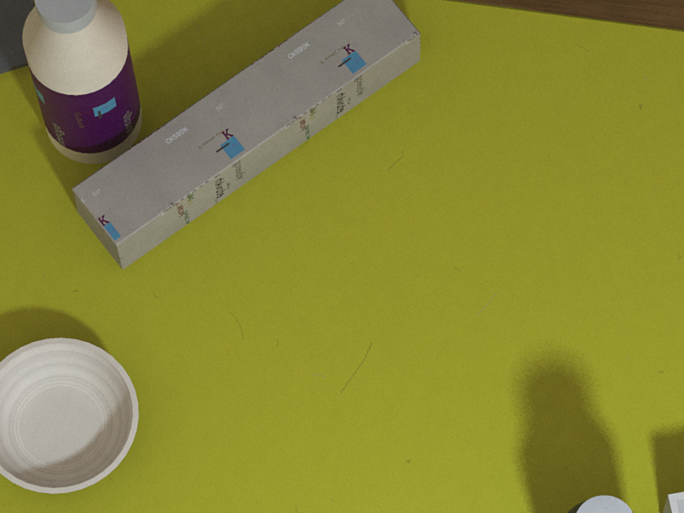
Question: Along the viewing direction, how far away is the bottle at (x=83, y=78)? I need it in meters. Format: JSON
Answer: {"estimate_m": 1.59}

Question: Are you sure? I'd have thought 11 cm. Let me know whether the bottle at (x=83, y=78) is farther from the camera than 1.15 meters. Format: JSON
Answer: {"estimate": true}

